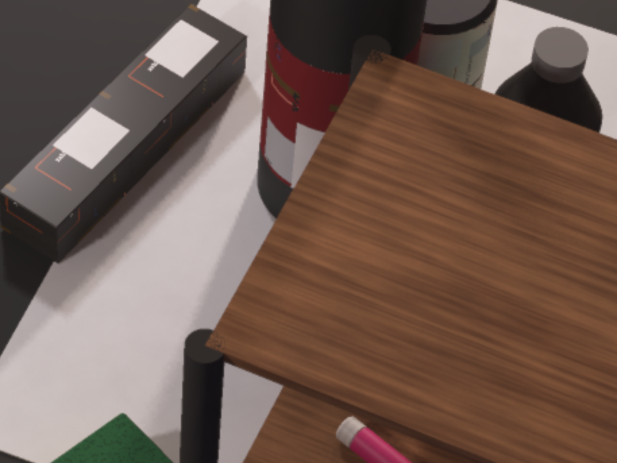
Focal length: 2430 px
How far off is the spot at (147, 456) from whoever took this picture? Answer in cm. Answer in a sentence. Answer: The distance between the lens and the spot at (147, 456) is 133.4 cm.
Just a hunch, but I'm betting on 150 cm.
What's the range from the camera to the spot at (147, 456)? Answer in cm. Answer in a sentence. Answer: The distance from the camera to the spot at (147, 456) is 133.4 cm.
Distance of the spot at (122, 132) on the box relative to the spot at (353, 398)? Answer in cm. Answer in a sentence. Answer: As the crow flies, the spot at (122, 132) on the box to the spot at (353, 398) is 36.7 cm.
